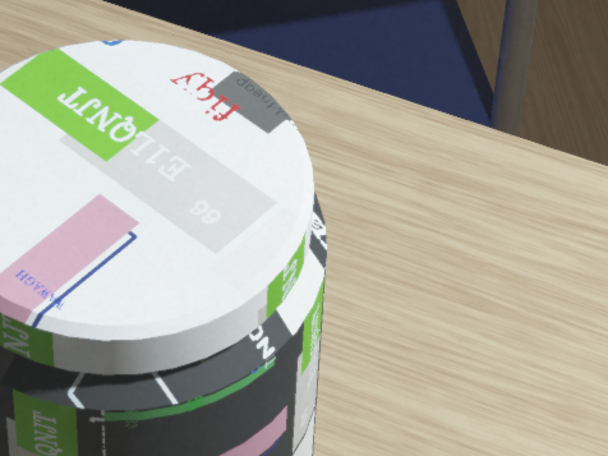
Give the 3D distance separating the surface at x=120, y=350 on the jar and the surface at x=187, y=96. 6.2 cm
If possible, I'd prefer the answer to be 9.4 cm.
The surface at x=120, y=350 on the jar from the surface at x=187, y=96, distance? 6.2 cm
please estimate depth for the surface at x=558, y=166 70.8 cm
